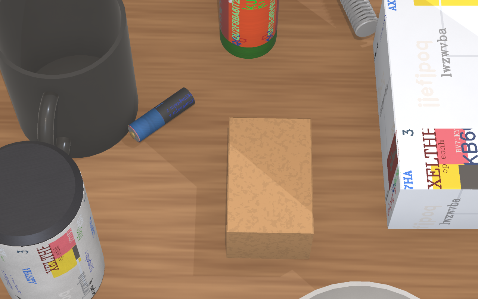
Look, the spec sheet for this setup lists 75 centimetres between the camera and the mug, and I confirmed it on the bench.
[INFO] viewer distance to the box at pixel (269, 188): 66.6 centimetres
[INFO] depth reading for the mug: 75 centimetres
